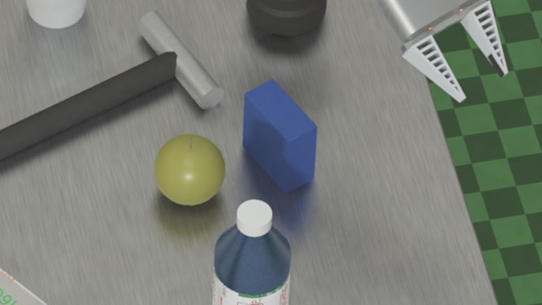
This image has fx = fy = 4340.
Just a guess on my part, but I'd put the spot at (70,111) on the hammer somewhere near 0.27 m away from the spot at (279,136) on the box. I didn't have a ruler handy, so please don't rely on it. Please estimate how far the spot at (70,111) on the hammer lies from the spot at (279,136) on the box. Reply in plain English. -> Approximately 0.21 m.
